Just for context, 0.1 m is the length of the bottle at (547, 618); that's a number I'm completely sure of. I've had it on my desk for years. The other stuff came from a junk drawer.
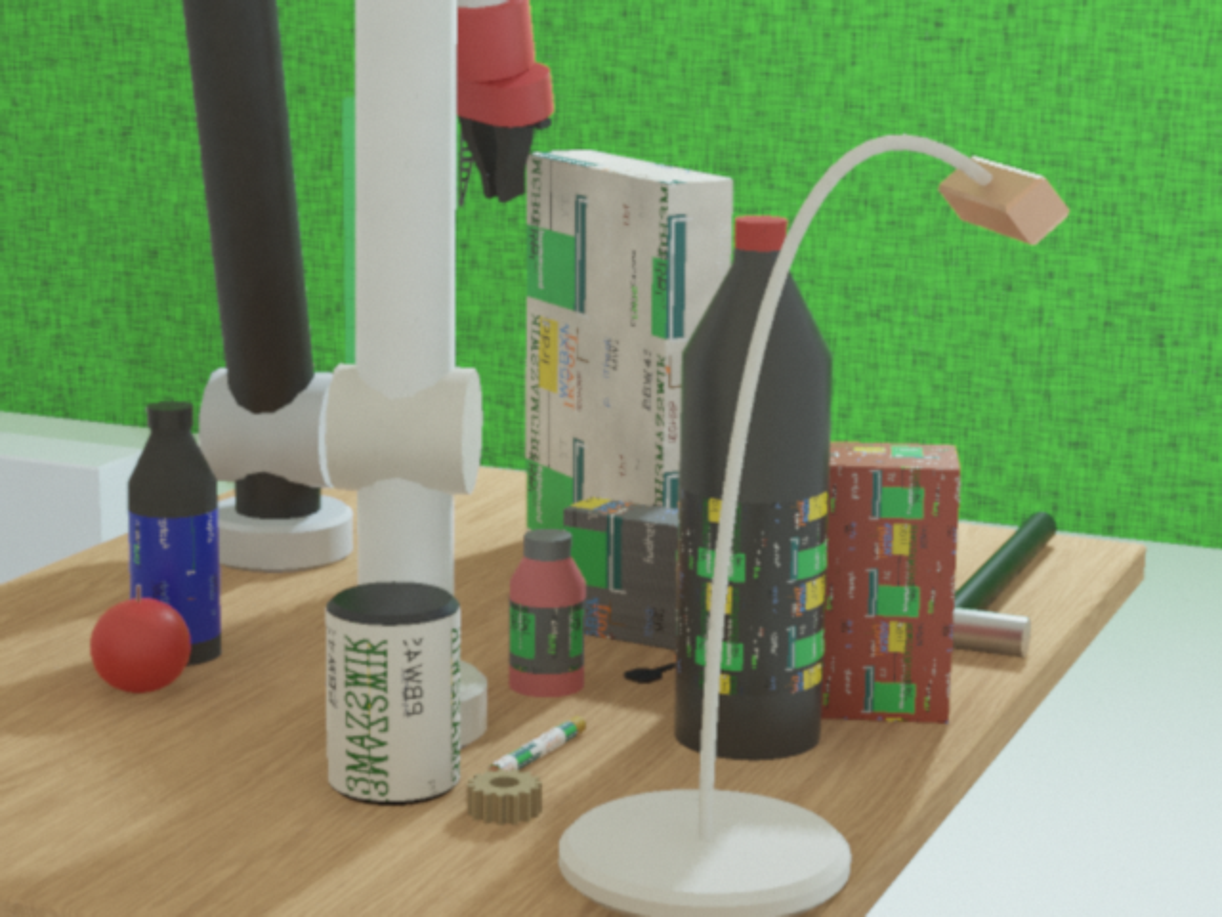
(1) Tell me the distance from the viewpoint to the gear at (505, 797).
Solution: 1.29 m.
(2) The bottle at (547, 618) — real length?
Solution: 0.1 m.
